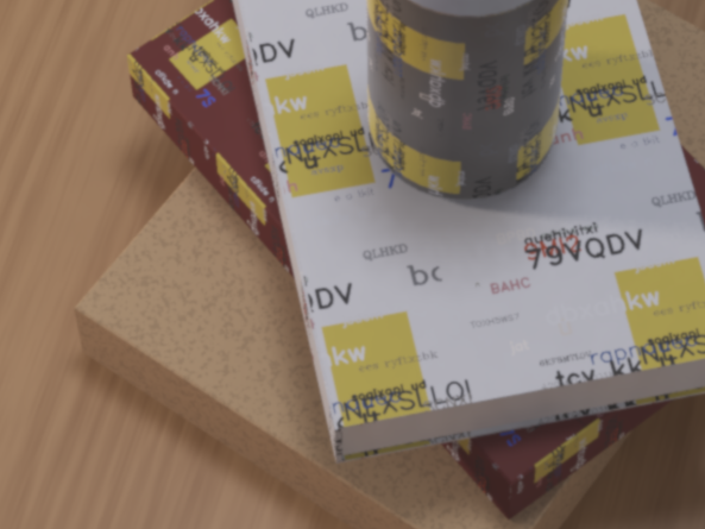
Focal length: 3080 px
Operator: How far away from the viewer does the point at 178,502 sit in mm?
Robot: approx. 1112 mm
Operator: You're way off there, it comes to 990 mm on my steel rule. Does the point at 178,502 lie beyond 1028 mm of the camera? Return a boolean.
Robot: false
